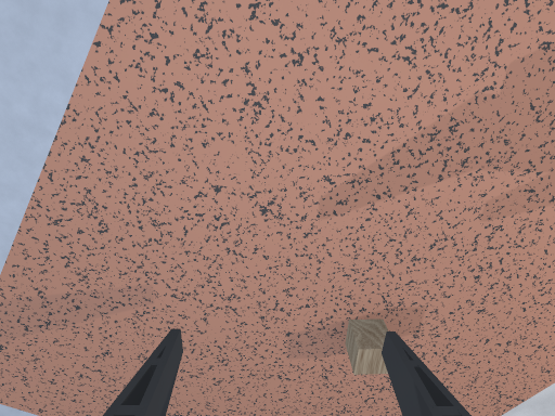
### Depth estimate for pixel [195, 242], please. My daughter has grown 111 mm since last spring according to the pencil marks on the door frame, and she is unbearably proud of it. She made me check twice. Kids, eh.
Estimated at 193 mm.

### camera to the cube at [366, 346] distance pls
It's about 207 mm away.

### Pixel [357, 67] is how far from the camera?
Roughly 152 mm from the viewpoint.

